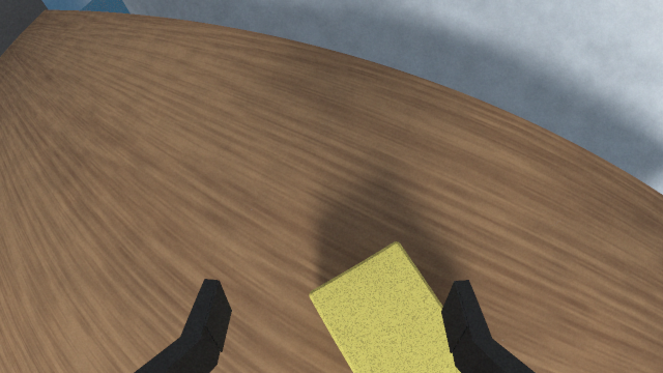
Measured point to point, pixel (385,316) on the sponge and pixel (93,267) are 263 millimetres apart.
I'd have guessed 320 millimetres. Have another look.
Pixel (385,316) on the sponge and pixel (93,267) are 263 millimetres apart.
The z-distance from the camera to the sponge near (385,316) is 170 millimetres.
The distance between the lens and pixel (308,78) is 311 millimetres.
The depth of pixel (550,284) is 192 millimetres.
